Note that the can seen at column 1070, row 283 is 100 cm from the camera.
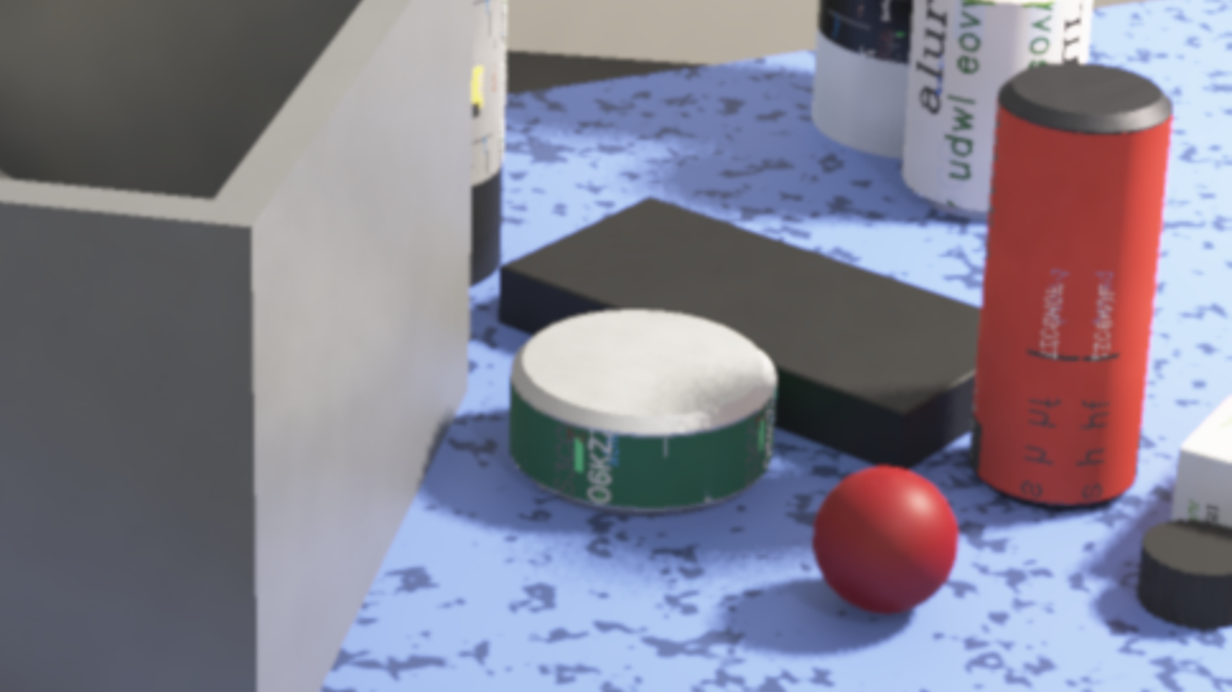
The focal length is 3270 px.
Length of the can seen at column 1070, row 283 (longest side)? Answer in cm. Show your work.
Distance: about 100.0 cm (given)
Opposite edges: (1053, 510), (1088, 61)
Apparent size = sqrt((1088 - 1053)^2 + (510 - 61)^2) = 450 px
Real size = distance * apparent size / focal length = 100.0 * 450 / 3270 = 13.8 cm
